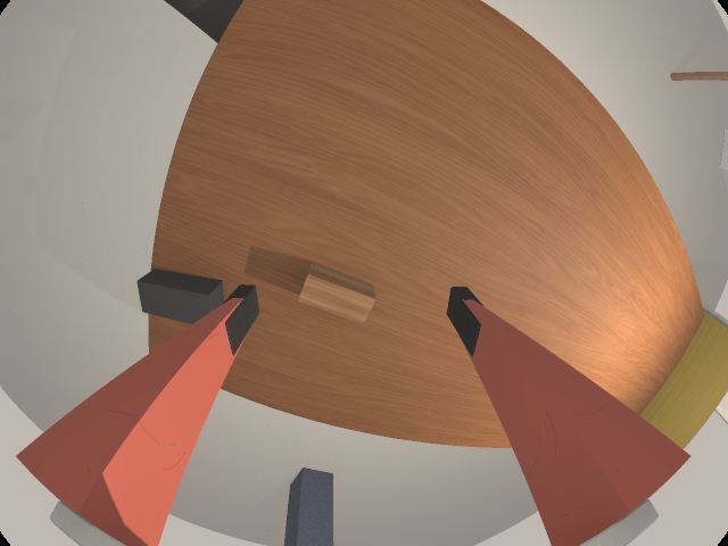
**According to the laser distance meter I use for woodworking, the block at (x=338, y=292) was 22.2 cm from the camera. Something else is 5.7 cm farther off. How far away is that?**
27.9 cm.

